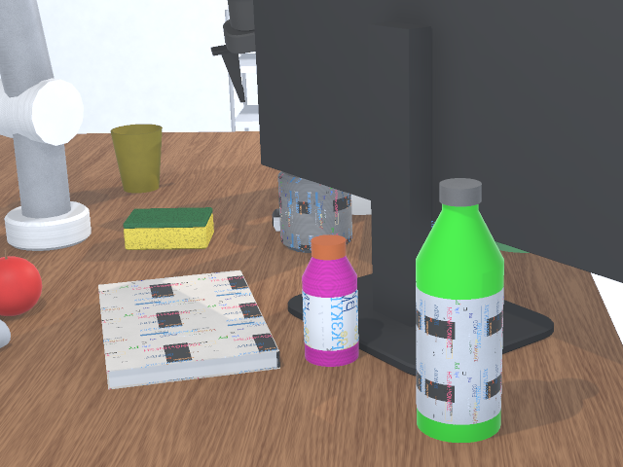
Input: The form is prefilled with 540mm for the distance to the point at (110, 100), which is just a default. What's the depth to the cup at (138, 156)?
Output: Roughly 1486mm.
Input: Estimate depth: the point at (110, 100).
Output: Approximately 4179mm.
